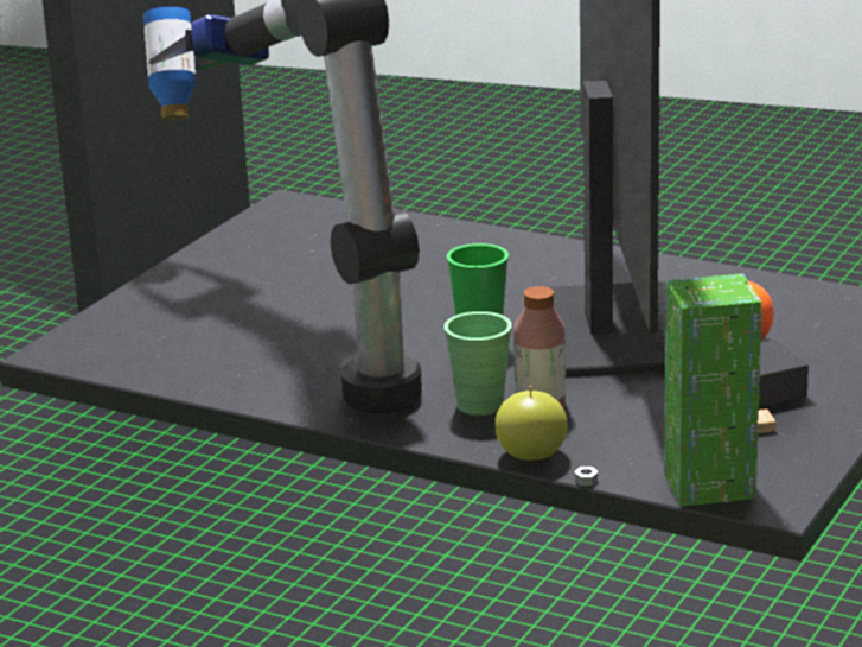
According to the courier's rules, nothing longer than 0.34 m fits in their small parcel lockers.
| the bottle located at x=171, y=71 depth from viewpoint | 2.56 m |
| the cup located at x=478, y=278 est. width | 0.06 m |
